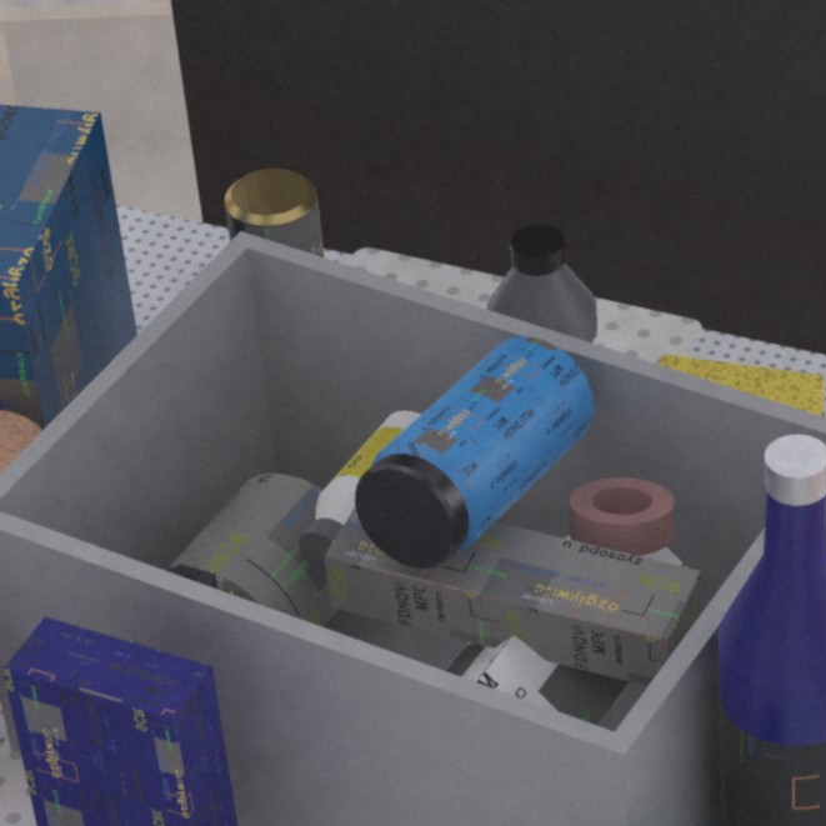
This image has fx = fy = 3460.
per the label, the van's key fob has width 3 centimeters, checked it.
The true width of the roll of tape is 5 centimeters.
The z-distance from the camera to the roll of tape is 179 centimeters.
